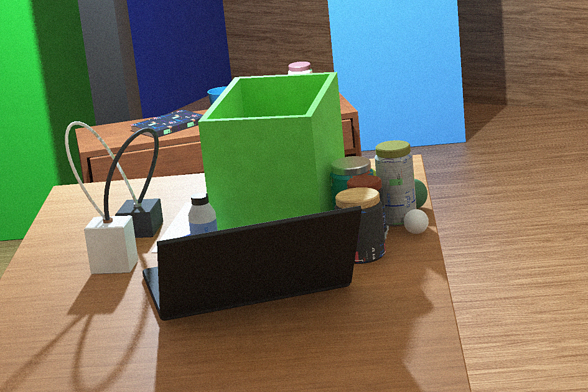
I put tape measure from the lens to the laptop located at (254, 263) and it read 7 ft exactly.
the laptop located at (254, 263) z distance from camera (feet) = 7
